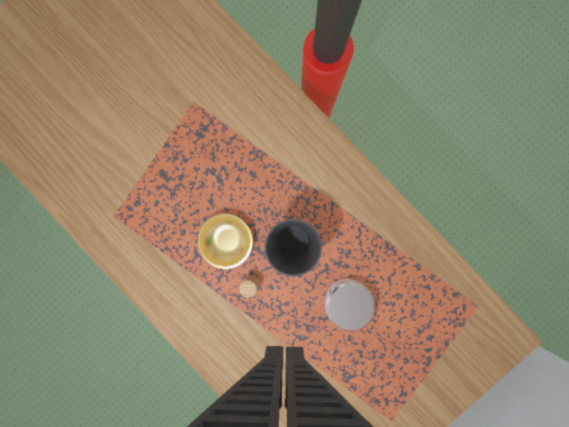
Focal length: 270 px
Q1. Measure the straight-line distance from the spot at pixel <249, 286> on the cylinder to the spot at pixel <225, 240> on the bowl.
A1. approximately 9.8 cm

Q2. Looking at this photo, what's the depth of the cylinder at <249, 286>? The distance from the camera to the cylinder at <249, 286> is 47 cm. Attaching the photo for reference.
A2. 47 cm

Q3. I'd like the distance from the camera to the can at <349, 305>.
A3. approximately 47.1 cm

